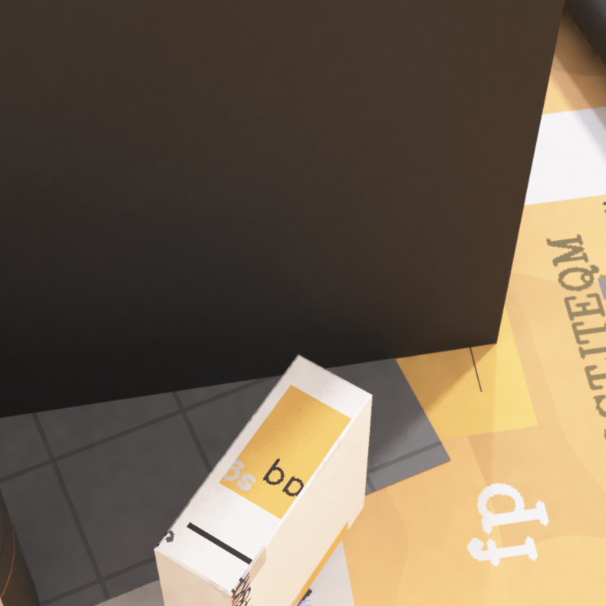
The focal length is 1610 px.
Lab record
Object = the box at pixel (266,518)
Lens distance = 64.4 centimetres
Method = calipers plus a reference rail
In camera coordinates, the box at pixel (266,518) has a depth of 64.4 centimetres.
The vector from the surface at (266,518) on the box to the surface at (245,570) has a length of 2.4 centimetres.
